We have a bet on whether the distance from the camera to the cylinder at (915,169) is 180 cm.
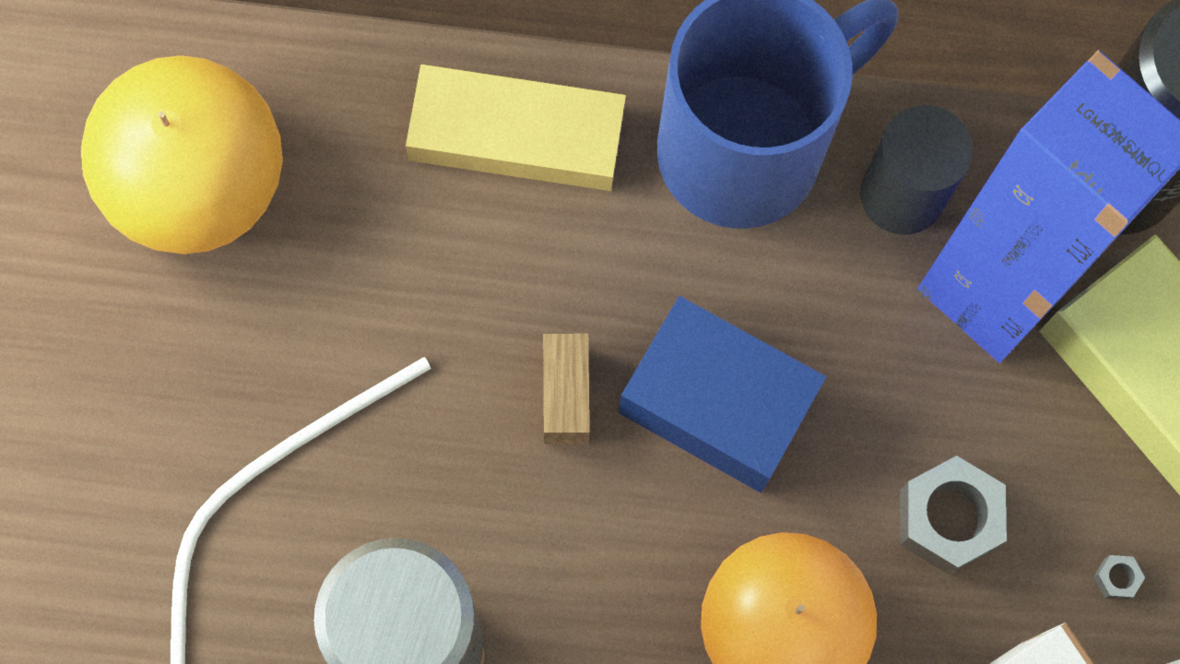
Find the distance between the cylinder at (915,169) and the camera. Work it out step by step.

Physical size ≈ 3.4 cm
Opposite edges: (876, 150), (954, 189)
Size in the image = sqrt((954 - 876)^2 + (189 - 150)^2) = 87 px
Focal length ≈ 2040 px
Distance = focal length * physical size / size in the image = 2040 * 3.4 / 87 = 79.7 cm
